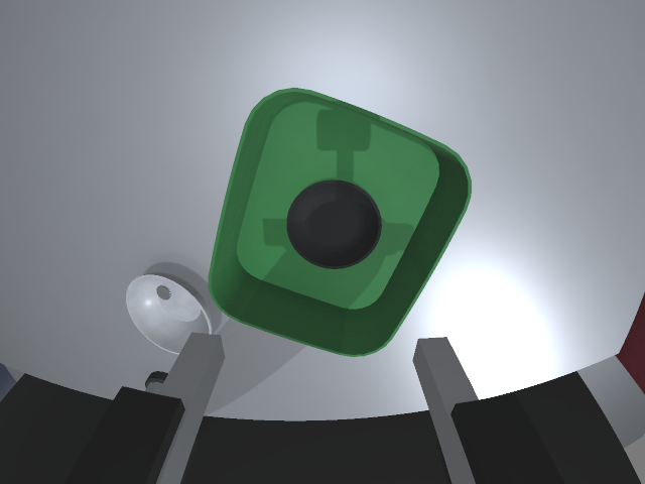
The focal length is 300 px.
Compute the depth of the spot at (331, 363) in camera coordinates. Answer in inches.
15.1 inches
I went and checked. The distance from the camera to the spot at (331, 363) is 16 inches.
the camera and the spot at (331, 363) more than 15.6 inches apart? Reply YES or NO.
YES
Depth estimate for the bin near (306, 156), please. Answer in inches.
11.5 inches
